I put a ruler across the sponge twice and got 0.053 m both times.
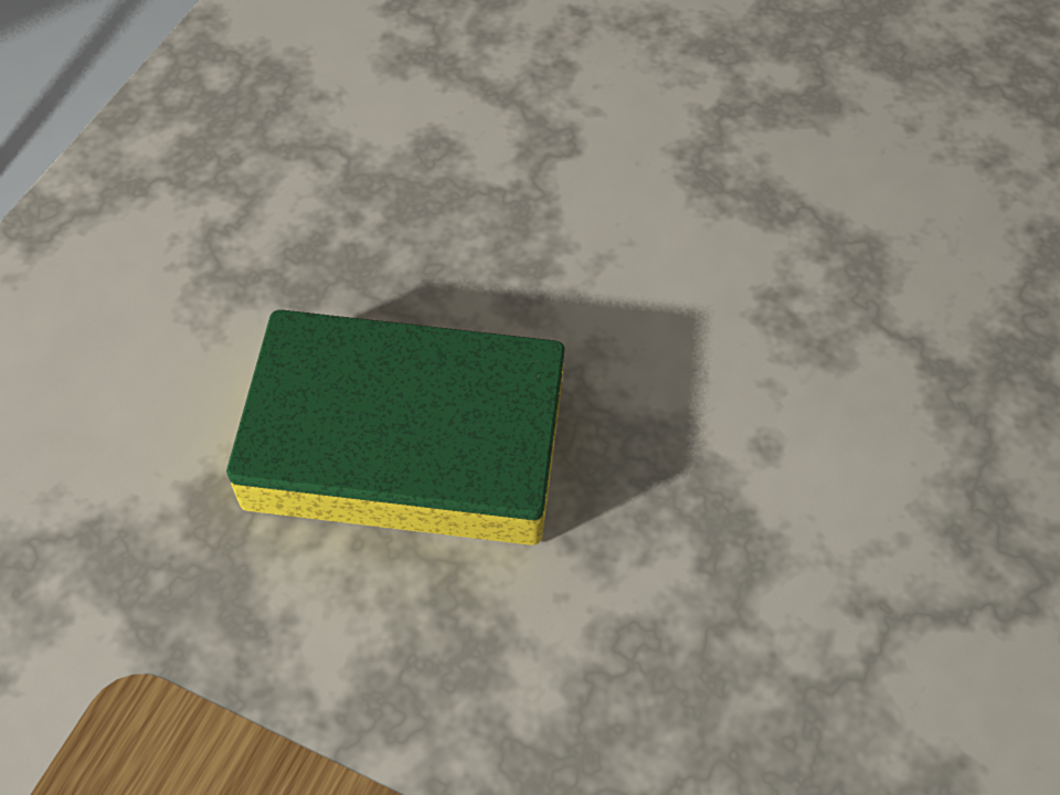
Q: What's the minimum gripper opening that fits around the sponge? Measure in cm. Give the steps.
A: Physical span = 5.3 cm, as given
No estimate is needed, so the answer is 5.3 cm.
